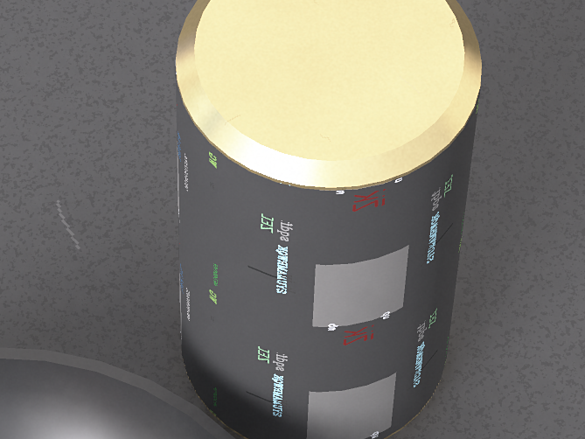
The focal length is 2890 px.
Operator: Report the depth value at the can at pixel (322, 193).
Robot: Around 60.6 cm.
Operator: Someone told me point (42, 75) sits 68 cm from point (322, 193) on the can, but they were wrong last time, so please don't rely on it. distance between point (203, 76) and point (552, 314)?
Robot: Around 15.1 cm.
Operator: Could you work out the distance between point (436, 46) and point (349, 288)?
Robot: Around 5.8 cm.
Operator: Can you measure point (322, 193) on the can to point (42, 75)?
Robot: Around 17.8 cm.
